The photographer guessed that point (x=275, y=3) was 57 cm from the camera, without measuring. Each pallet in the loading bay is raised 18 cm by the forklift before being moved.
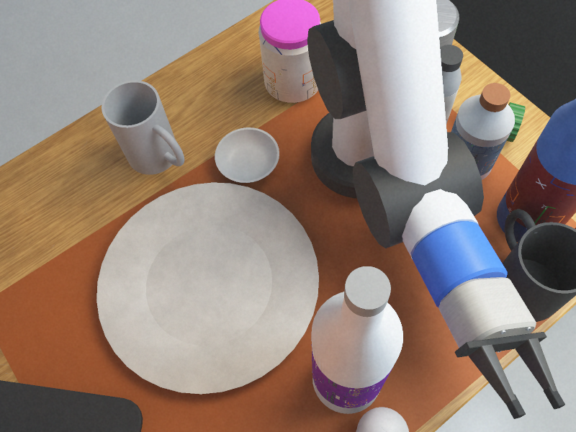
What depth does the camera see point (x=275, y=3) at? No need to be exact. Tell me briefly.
Relative to the camera, point (x=275, y=3) sits at a depth of 75 cm.
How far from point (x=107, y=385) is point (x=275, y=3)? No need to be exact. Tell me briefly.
As the crow flies, point (x=275, y=3) to point (x=107, y=385) is 50 cm.
